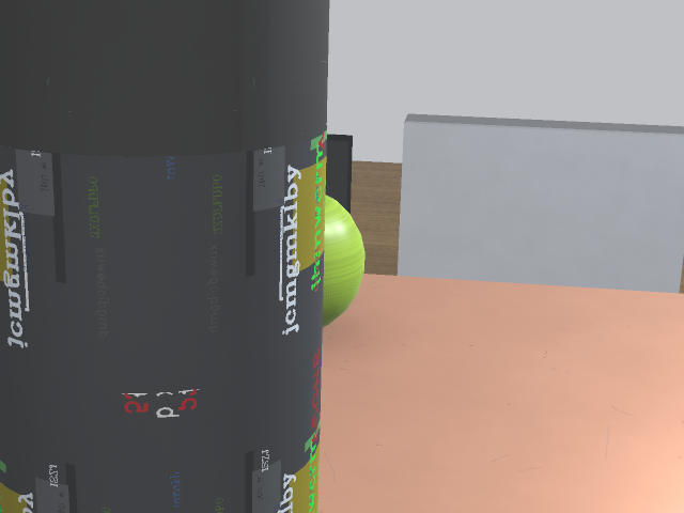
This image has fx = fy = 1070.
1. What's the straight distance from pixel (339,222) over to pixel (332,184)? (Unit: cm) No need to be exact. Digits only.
318
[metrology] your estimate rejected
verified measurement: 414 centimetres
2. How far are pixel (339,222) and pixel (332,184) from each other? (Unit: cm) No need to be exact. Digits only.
414
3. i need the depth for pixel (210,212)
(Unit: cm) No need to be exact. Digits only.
30
